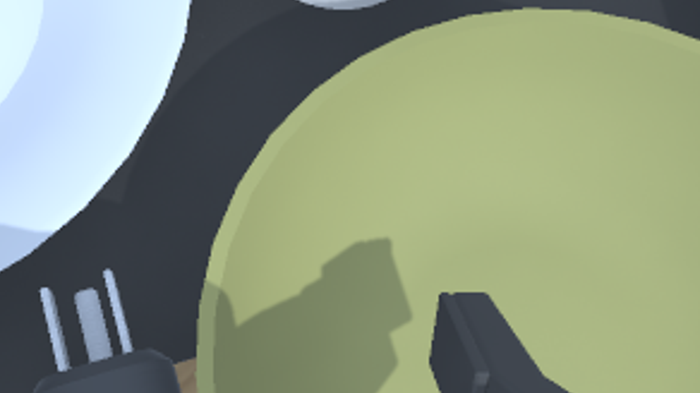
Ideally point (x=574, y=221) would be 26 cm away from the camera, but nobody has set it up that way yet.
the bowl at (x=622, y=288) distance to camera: 20 cm
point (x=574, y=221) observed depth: 20 cm
